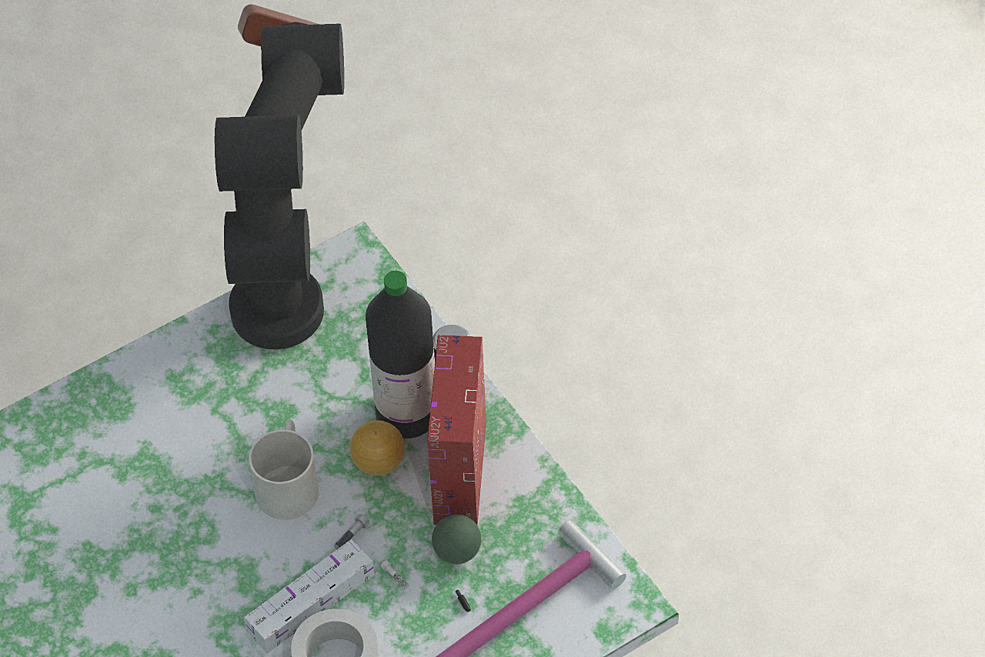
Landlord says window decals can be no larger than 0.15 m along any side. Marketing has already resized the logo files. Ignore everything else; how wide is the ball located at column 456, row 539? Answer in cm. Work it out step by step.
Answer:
Depth ≈ 356.9 cm
Endpoints: (432, 539), (481, 539)
Size in pixels = 481 − 432 = 49 px
Focal length ≈ 2680 px
Physical size = depth × size in pixels ÷ focal length = 356.9 × 49 ÷ 2680 = 6.5 cm
